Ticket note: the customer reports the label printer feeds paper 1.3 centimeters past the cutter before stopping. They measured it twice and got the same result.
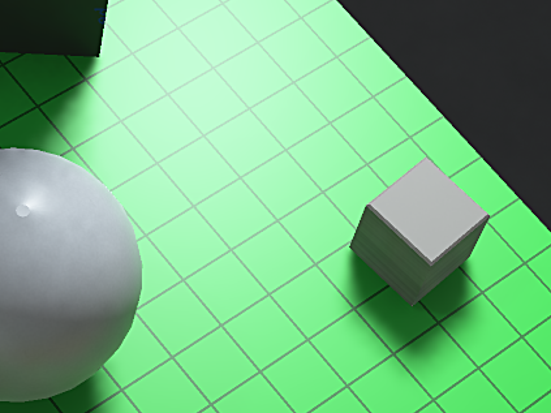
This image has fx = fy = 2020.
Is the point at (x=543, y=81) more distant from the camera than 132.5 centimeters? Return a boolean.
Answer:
True
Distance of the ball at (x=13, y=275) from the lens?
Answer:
50 centimeters from the camera.
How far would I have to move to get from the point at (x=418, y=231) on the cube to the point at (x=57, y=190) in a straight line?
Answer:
I'd say 11.2 centimeters.
